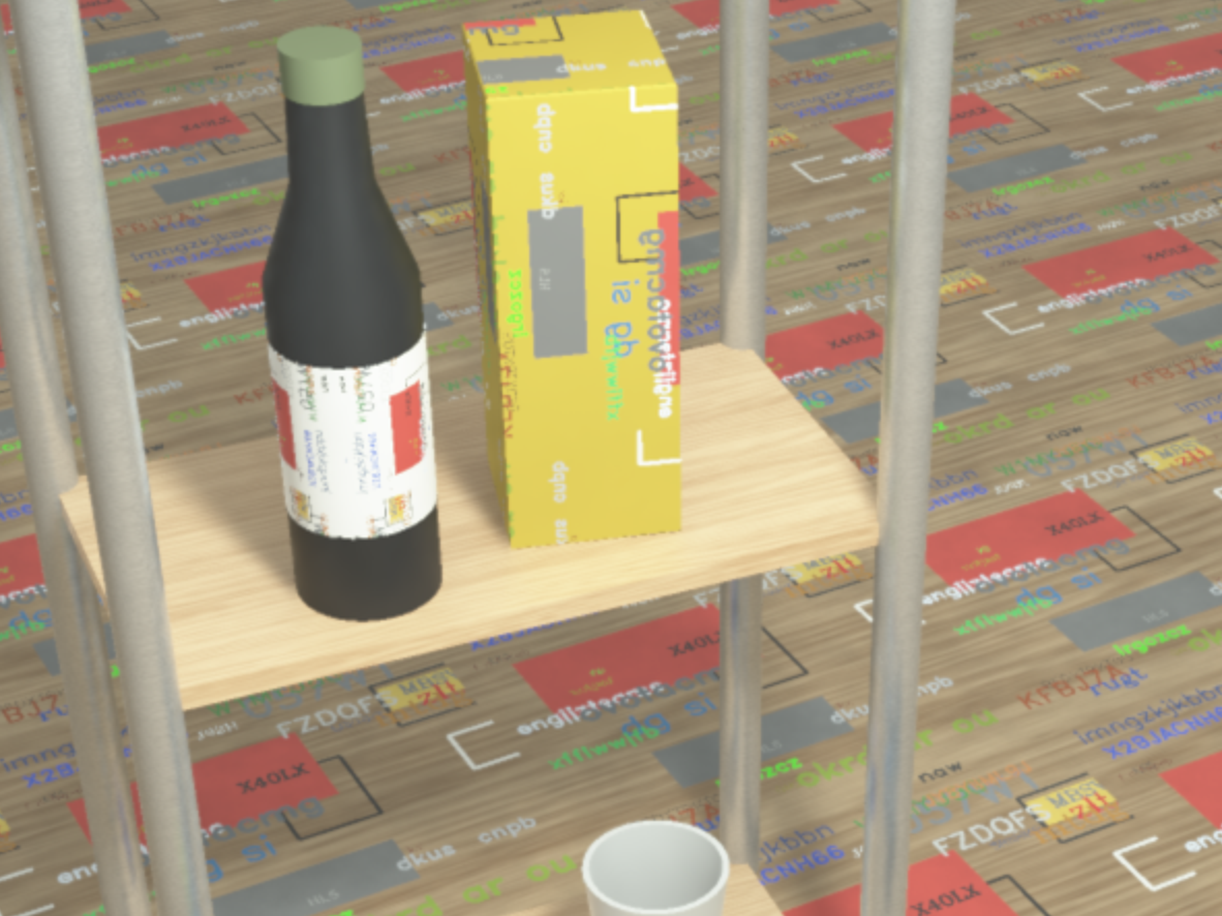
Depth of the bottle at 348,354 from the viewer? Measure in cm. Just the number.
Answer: 104.7
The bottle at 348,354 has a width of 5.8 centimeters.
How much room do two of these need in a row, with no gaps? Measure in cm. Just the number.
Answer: 11.6
